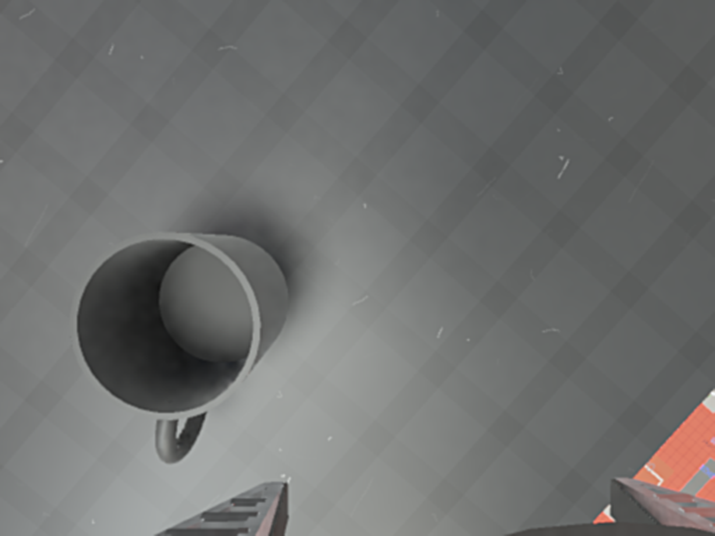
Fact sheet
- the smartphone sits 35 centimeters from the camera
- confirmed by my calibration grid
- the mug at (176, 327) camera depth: 29.6 centimeters
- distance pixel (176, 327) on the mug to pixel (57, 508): 14.4 centimeters
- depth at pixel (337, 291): 30 centimeters
